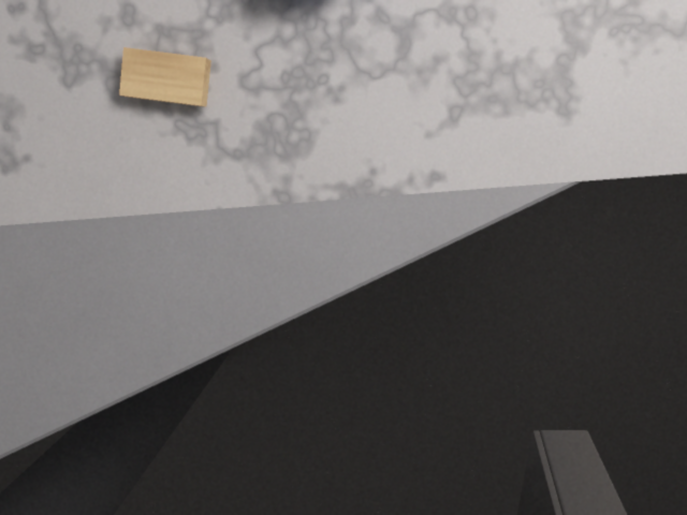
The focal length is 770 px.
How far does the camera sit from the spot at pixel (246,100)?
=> Roughly 0.373 metres
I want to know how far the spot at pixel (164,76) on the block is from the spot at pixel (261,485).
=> Roughly 1.075 metres
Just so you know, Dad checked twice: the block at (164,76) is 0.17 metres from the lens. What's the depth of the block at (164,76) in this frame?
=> 0.17 metres
